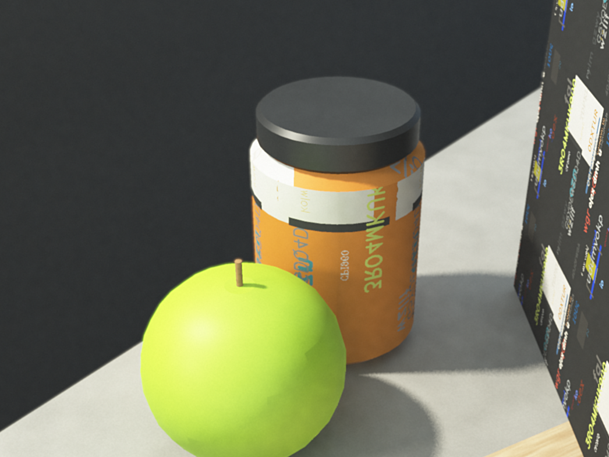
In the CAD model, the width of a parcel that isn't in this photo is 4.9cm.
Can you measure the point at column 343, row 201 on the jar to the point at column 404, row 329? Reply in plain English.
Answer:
Estimated: 8.1cm.
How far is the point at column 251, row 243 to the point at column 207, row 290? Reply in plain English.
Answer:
Around 52.5cm, point to point.
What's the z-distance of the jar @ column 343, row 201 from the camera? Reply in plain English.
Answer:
33cm.
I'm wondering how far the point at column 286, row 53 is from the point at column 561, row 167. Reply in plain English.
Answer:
46.7cm
